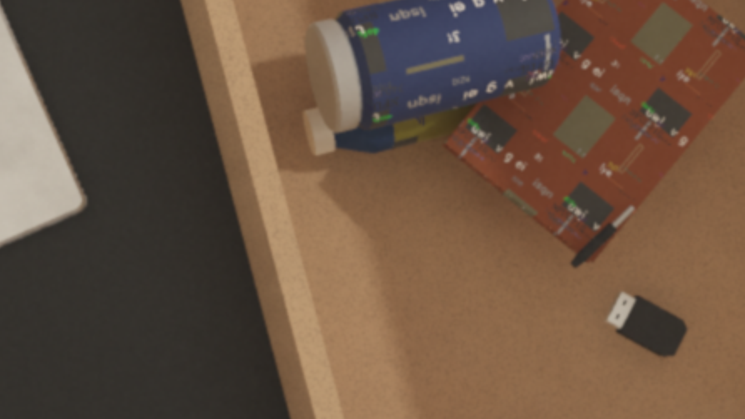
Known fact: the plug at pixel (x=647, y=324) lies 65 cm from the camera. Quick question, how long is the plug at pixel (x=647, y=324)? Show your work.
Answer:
Depth = 65.0 cm (as stated)
Opposite edges: (612, 307), (681, 342)
Size in pixels = sqrt((681 - 612)**2 + (342 - 307)**2) = 77 px
Focal length ~ 970 px
Physical size = depth * size in pixels / focal length = 65.0 * 77 / 970 = 5.2 cm
